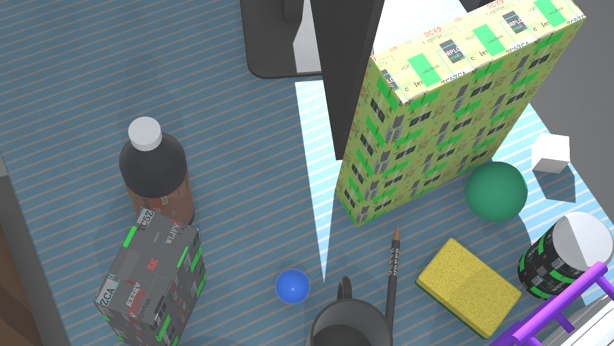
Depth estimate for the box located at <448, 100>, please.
678 millimetres
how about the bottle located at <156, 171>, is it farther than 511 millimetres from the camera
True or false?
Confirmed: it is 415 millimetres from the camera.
false
